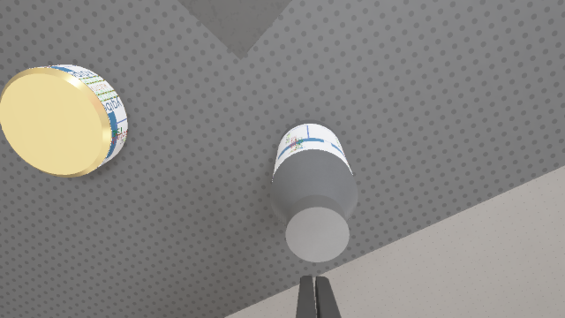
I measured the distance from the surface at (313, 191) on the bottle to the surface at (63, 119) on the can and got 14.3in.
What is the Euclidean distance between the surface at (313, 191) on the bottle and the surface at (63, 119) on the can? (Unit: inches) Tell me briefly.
According to the information above, 14.3in.

